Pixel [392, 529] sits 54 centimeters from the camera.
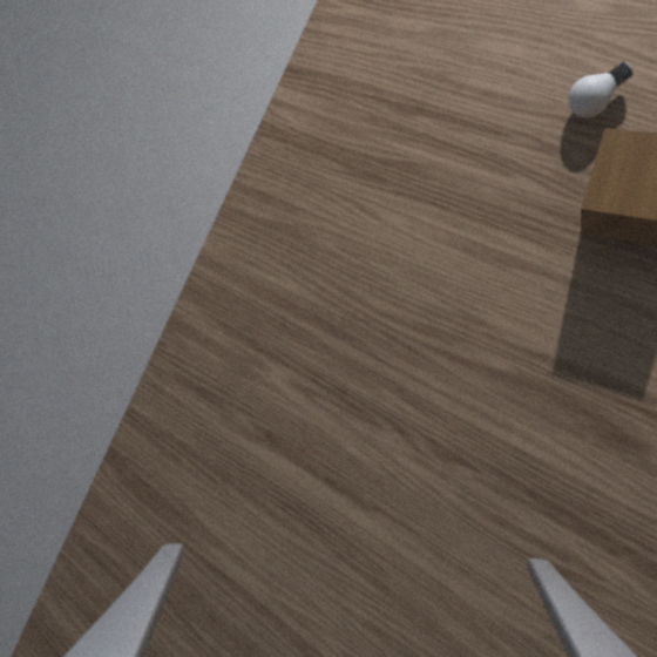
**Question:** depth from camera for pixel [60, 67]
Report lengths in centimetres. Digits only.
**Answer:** 228.5

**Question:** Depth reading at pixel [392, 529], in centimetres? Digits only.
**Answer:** 54

